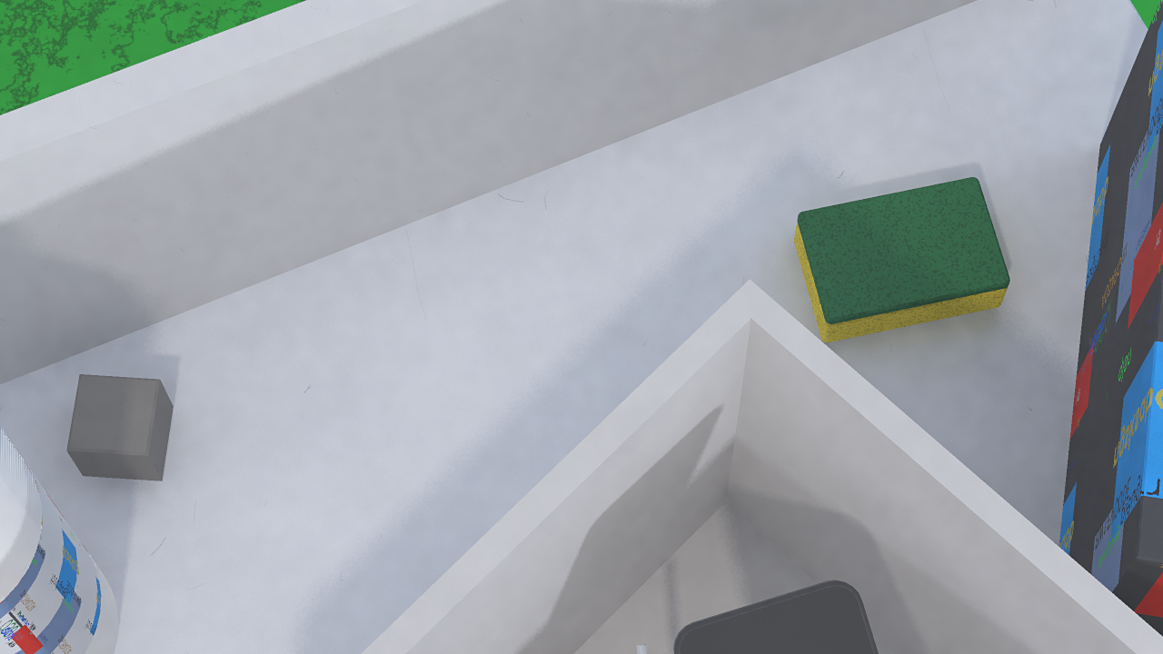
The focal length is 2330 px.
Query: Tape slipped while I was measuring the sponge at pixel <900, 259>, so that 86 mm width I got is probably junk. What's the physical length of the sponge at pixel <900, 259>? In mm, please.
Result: 92
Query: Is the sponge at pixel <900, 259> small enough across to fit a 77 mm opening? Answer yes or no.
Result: Yes.
